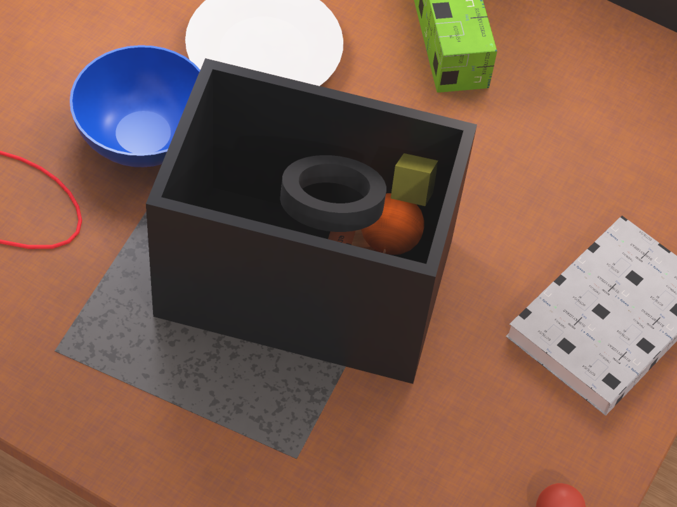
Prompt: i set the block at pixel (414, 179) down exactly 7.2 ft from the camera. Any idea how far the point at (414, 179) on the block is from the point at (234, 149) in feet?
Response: 1 ft

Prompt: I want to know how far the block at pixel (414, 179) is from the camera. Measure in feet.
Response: 7.2 ft

